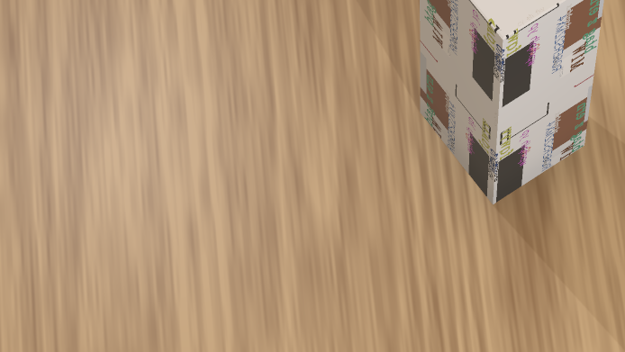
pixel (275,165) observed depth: 1.41 m
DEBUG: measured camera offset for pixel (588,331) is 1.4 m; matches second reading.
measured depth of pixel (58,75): 1.48 m
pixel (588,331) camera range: 1.4 m
